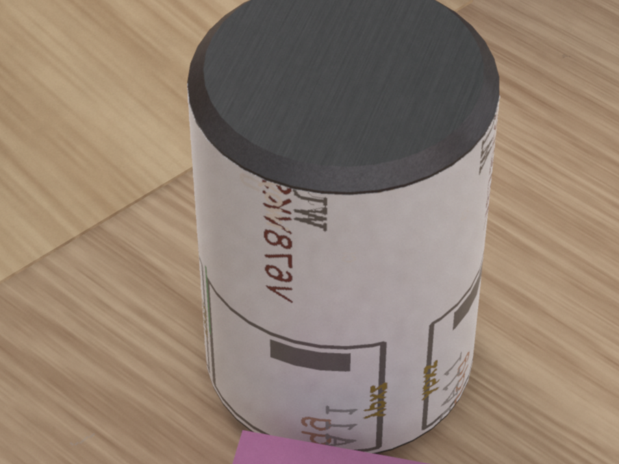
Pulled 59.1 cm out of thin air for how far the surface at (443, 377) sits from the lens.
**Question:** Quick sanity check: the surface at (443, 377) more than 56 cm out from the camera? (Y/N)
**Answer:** N

